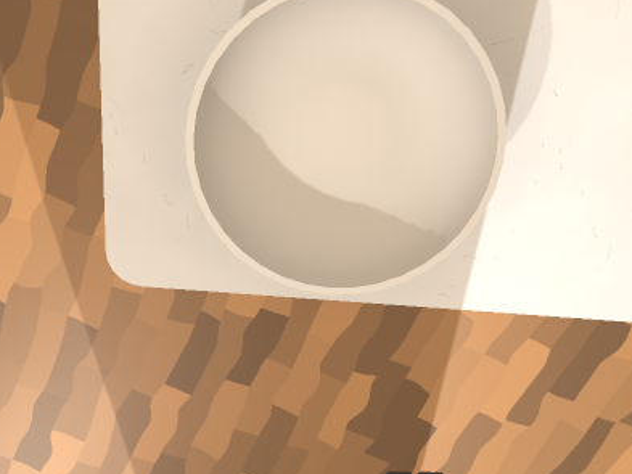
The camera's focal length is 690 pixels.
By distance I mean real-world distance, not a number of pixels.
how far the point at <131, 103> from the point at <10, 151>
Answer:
approx. 55 mm
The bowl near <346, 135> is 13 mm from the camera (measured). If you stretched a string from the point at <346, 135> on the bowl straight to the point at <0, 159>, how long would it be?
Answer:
approx. 143 mm
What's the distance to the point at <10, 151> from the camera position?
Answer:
approx. 281 mm
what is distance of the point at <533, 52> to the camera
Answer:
approx. 276 mm
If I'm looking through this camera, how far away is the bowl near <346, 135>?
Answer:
I think there's been a mix-up: it looks like 280 mm, not 13 mm.
